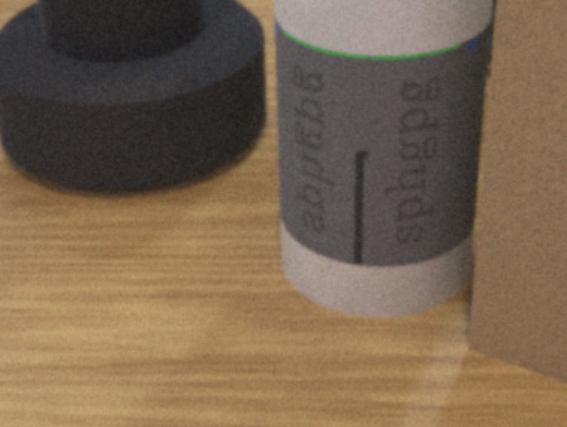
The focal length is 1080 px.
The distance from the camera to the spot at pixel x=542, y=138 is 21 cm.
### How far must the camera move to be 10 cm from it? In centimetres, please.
11

